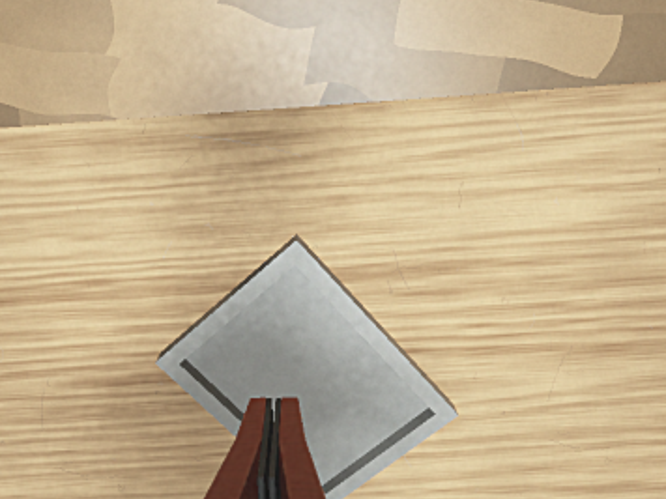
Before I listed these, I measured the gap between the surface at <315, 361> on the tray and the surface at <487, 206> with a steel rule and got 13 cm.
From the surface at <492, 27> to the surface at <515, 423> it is 23 cm.
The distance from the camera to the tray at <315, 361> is 33 cm.
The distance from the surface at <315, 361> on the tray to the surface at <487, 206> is 13 cm.
